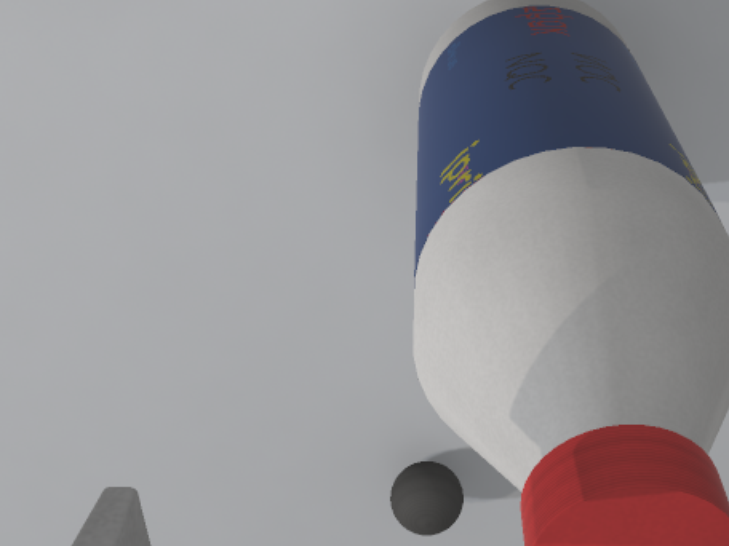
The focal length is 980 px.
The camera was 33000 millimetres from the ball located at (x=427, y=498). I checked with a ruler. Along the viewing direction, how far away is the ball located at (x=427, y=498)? I think there's been a mix-up: it looks like 337 millimetres, not 33000 millimetres.
